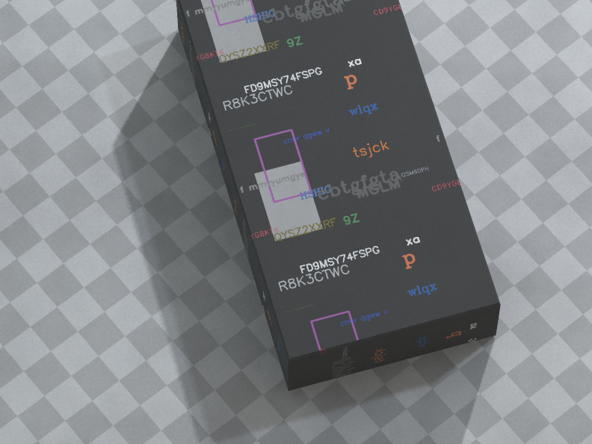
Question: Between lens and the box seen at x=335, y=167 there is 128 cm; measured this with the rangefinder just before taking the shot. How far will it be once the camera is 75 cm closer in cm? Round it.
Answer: 53 cm

